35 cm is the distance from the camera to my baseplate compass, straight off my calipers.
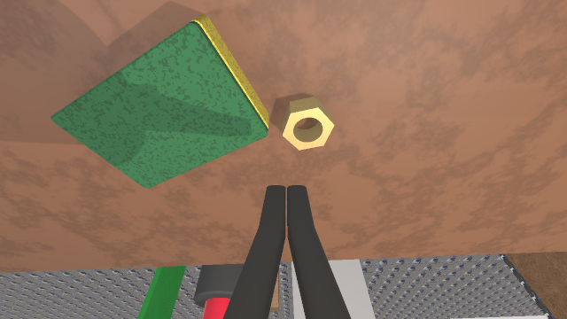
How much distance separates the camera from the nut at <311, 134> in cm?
17.2 cm.
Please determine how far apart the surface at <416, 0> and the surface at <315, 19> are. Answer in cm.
Roughly 5.6 cm.
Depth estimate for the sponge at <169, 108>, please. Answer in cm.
I'd say 13.5 cm.
